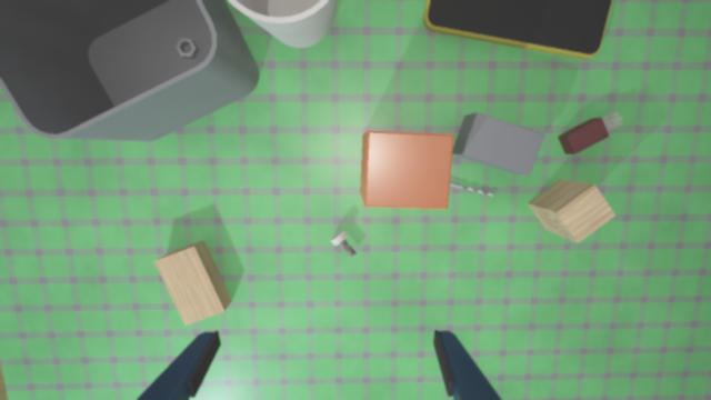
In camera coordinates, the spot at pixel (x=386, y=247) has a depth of 29.1 cm.
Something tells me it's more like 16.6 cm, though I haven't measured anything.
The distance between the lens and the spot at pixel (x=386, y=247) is 29.1 cm.
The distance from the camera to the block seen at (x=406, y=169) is 20.9 cm.
